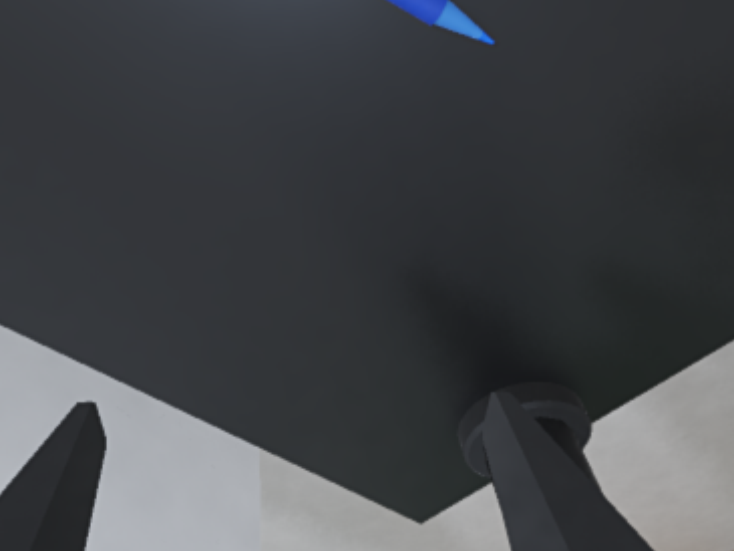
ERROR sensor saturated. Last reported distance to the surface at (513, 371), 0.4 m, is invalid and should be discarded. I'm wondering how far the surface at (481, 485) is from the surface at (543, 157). 0.29 m
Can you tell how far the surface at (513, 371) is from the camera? 0.436 m
